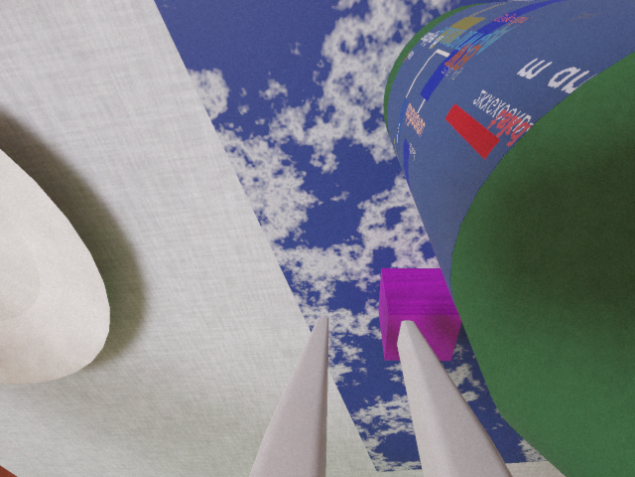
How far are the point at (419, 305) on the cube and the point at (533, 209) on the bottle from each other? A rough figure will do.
0.14m.
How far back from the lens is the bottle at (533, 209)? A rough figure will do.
0.04m.
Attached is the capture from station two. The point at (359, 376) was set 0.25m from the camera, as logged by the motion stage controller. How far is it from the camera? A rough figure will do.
0.25m.
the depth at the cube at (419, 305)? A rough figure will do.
0.17m.
